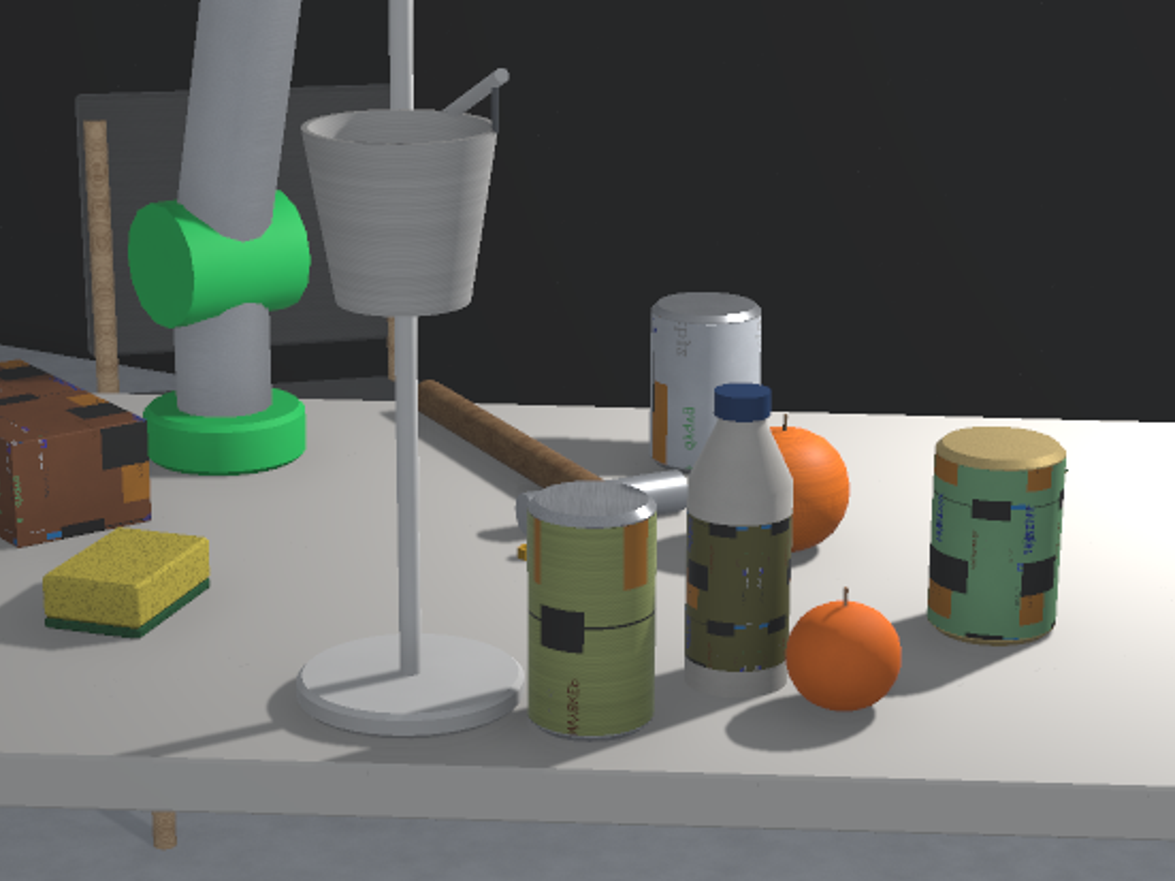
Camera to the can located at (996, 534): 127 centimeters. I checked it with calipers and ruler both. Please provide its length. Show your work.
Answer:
Depth ~ 127.0 cm (given)
Endpoints: (989, 645), (1001, 428)
Apparent span = sqrt((1001 - 989)**2 + (645 - 428)**2) = 217 px
Focal length ~ 2740 px
Actual span = depth * apparent span / focal length = 127.0 * 217 / 2740 = 10.1 cm
